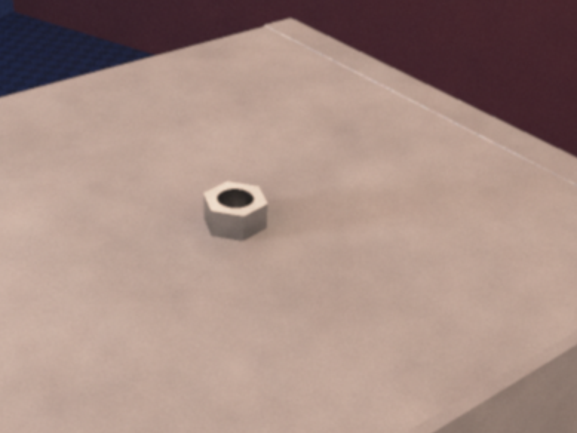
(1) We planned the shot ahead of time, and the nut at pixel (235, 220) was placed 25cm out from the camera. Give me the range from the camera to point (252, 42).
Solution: approx. 37cm
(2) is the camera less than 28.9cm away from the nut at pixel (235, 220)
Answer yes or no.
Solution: yes
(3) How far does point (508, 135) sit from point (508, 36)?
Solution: approx. 208.6cm
